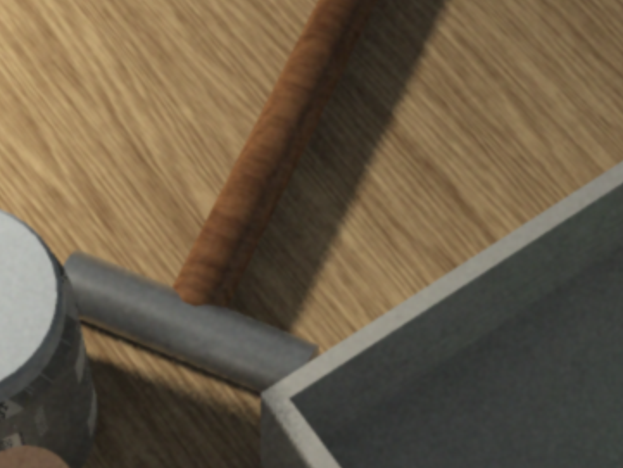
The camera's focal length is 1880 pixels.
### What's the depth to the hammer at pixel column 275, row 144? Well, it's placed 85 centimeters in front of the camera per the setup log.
85 centimeters

